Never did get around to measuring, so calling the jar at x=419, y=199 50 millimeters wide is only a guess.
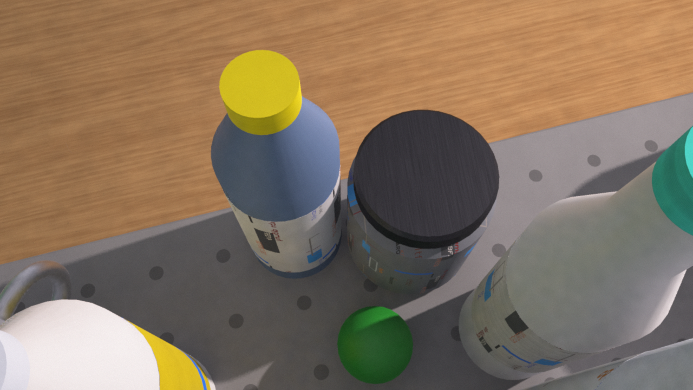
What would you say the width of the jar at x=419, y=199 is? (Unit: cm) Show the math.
Distance from the camera: about 29.0 cm
Opposite edges: (347, 201), (496, 201)
Apparent size = 496 - 347 = 149 px
Focal length: about 590 px
Physical size = distance from the camera * apparent size / focal length = 29.0 * 149 / 590 = 7.3 cm
